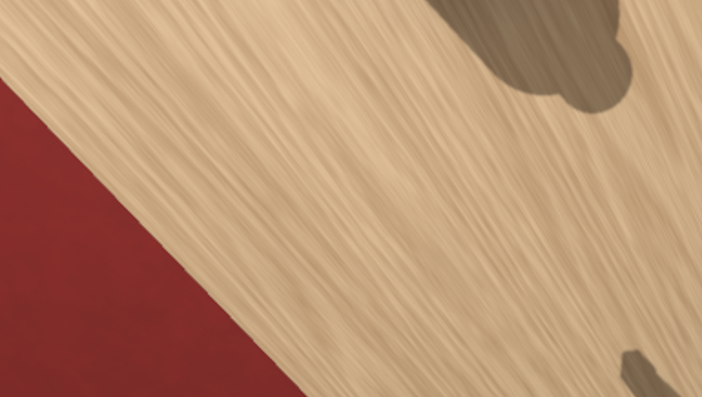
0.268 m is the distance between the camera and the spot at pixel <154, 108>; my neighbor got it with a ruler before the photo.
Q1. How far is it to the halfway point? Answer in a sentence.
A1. That comes to 0.134 m.

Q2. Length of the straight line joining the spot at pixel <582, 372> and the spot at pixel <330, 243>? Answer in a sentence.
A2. It comes to 0.128 m.

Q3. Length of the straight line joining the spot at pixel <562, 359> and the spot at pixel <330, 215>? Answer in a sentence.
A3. I get 0.121 m.

